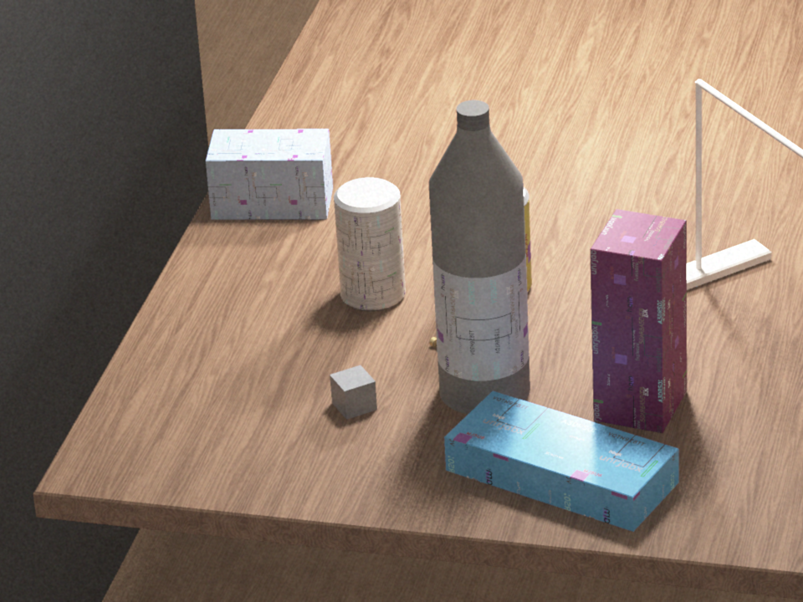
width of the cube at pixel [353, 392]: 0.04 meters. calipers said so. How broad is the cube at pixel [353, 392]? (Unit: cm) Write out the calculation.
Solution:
Actual size = 4.0 cm (your figure)
So the width is 4.0 cm.
